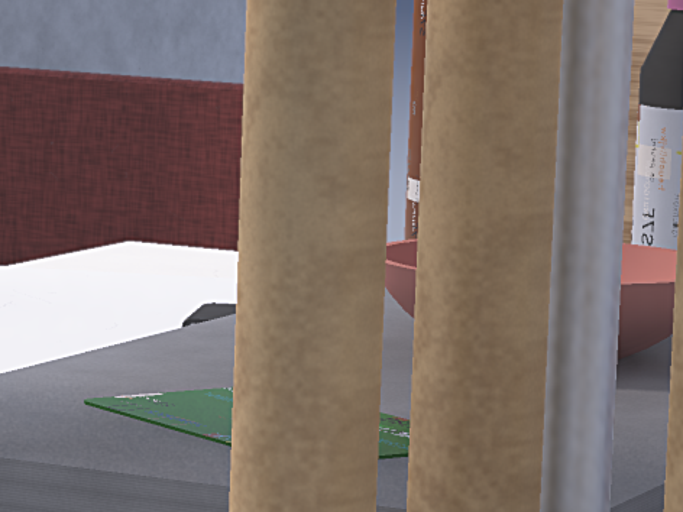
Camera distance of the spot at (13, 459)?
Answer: Maybe 73.8 centimetres.
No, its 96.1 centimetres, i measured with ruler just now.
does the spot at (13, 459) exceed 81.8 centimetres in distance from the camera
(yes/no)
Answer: yes
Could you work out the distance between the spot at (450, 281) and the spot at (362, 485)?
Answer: I get 8.6 centimetres.
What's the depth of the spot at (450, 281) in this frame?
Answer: 84 centimetres from the camera.
